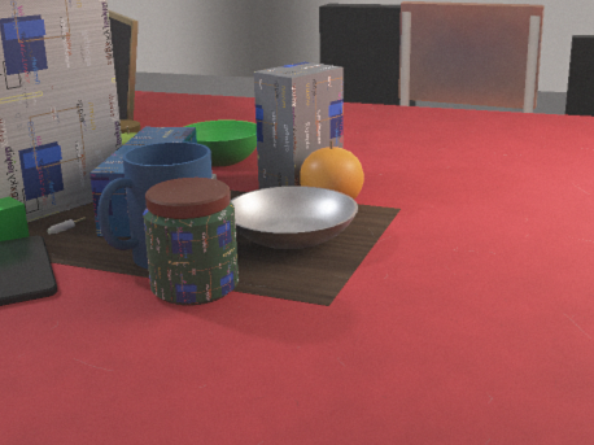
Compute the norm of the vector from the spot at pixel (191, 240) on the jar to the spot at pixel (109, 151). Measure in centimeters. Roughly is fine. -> 35 cm.
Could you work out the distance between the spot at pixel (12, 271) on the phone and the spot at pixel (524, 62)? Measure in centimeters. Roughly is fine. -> 177 cm.
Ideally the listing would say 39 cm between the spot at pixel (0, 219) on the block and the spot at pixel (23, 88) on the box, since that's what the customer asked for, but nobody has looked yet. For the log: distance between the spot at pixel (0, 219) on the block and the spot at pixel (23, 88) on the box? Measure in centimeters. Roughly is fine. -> 15 cm.
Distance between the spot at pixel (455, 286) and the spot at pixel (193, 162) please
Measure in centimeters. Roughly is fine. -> 28 cm.
